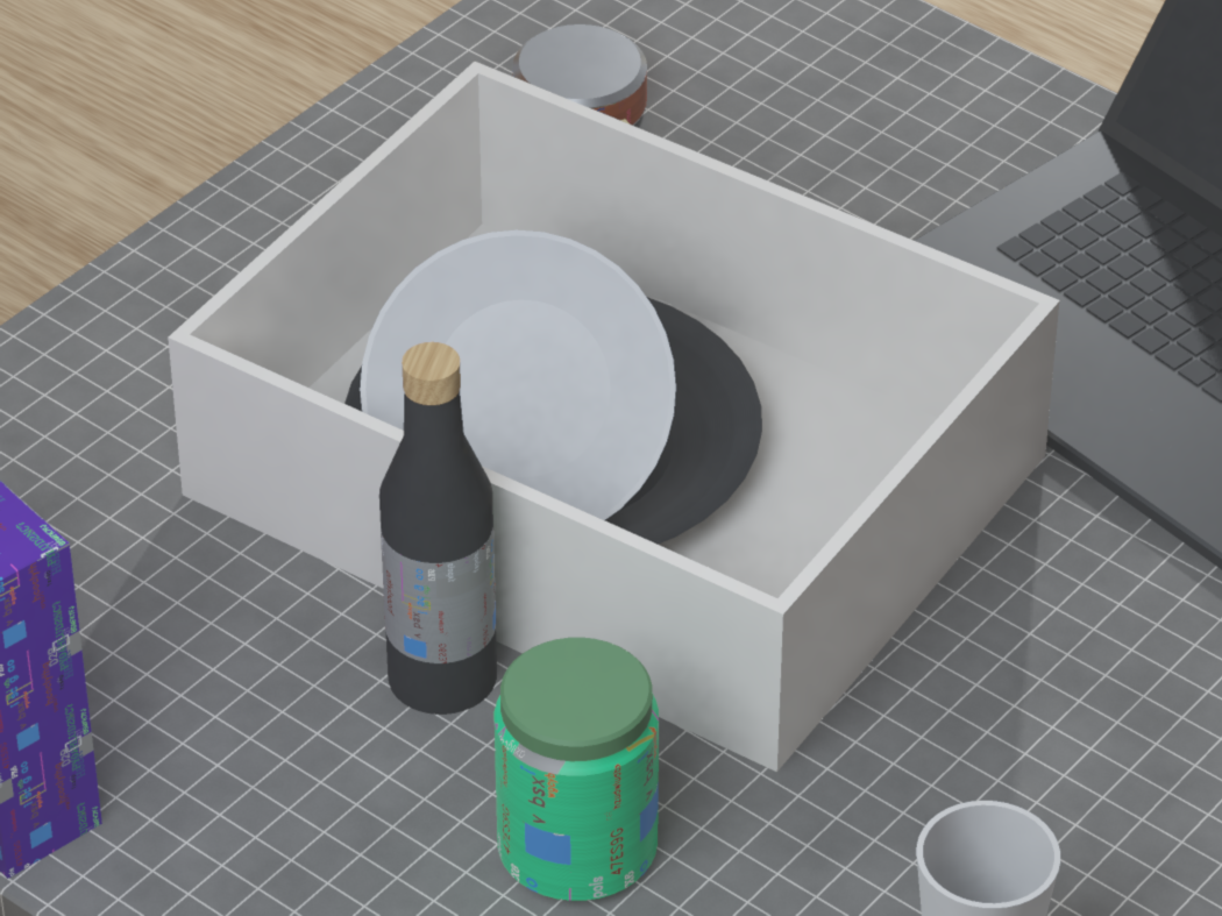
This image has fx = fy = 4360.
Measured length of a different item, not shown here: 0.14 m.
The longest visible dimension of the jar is 0.14 m.
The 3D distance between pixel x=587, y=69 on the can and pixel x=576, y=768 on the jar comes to 0.67 m.
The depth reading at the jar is 2.21 m.
